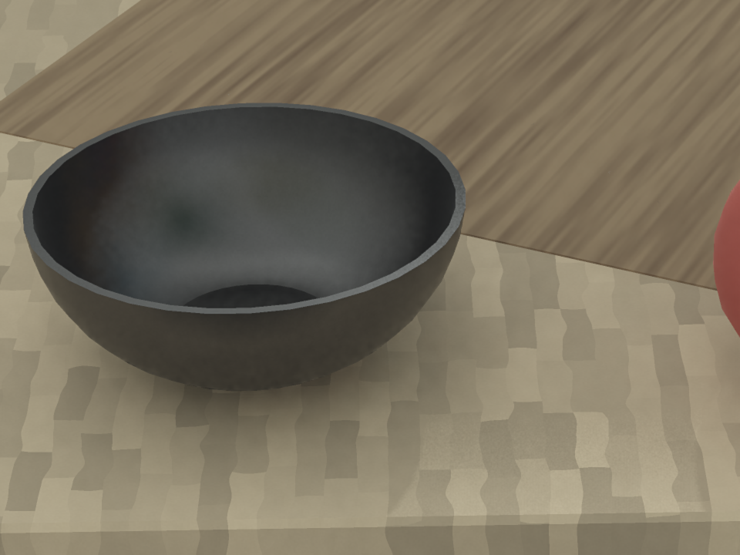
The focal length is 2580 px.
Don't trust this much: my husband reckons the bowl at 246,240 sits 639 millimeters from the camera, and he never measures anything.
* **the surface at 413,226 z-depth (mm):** 819
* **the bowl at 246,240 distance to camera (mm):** 844
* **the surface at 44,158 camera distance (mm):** 922
